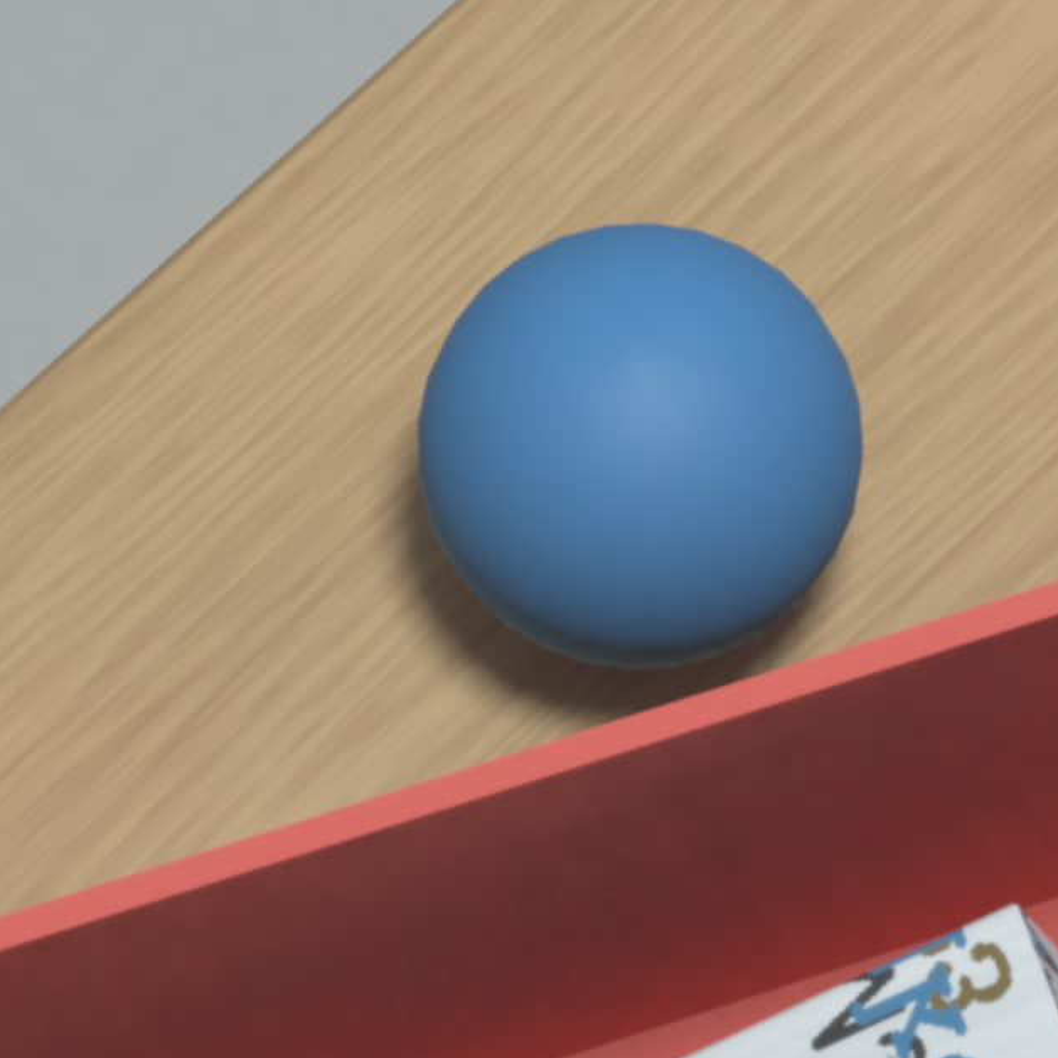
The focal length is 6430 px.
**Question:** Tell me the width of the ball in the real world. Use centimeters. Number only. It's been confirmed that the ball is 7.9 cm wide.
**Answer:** 7.9

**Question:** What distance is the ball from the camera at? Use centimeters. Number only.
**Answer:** 112

